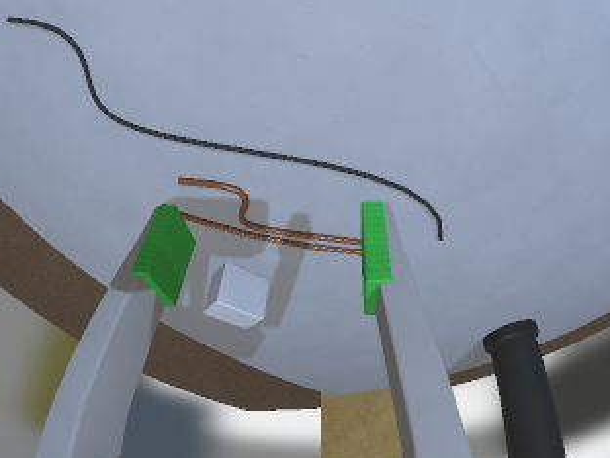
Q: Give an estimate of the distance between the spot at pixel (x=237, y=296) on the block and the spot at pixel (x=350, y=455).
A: Around 135.6 cm.
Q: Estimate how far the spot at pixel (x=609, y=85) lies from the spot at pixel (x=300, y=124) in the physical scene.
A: Around 20.9 cm.
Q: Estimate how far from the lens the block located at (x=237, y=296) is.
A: Around 28.2 cm.
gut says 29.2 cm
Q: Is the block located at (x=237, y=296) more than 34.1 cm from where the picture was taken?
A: No.
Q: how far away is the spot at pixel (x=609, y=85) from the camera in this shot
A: Around 13.5 cm.
